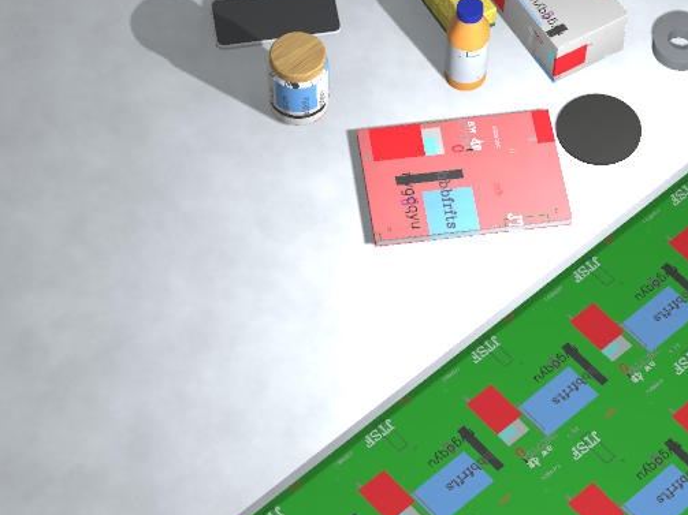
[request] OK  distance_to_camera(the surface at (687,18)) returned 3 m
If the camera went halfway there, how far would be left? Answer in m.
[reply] 1.5 m
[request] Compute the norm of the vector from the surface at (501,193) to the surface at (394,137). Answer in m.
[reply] 0.16 m
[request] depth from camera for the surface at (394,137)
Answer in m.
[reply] 2.9 m
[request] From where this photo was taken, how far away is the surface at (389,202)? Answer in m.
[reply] 2.85 m
